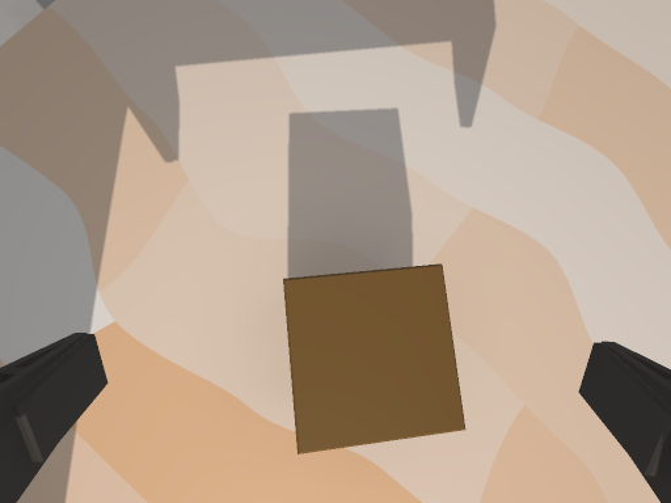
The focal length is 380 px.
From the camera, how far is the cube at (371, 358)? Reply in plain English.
9.3 centimeters.
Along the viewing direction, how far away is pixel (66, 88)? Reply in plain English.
Looks like 13.8 centimeters.
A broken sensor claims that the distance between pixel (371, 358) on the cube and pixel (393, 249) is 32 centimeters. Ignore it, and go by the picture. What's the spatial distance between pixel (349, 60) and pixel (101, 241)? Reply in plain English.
My estimate is 11.4 centimeters.
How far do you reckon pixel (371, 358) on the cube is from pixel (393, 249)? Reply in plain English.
approx 5.6 centimeters
